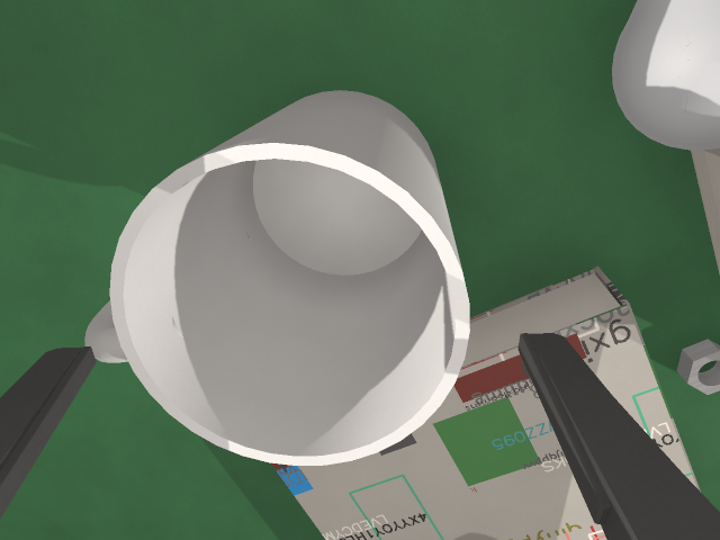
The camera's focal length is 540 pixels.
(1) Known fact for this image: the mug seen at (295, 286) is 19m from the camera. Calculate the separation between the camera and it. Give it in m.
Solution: About 0.211m, going by the photo. Is 19m a typo?
